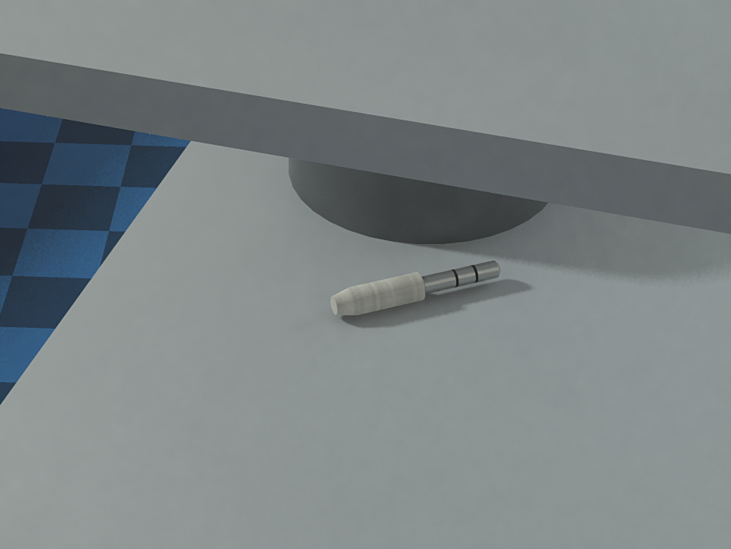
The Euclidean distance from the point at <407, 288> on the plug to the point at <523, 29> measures 22 centimeters.
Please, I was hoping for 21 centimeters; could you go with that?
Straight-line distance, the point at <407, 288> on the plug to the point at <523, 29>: 22 centimeters.
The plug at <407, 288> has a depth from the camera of 68 centimeters.
